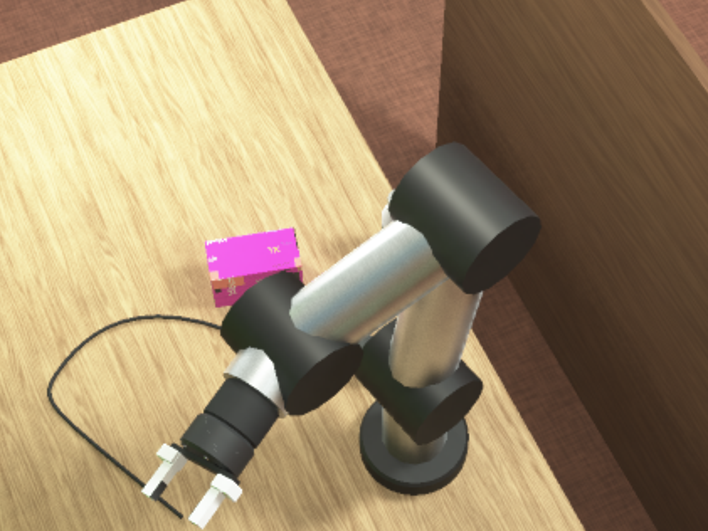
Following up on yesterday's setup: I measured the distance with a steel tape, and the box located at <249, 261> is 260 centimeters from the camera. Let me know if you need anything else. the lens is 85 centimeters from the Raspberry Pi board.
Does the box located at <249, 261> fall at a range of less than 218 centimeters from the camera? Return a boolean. false
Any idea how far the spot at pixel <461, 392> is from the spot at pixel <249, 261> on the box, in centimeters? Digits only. 53
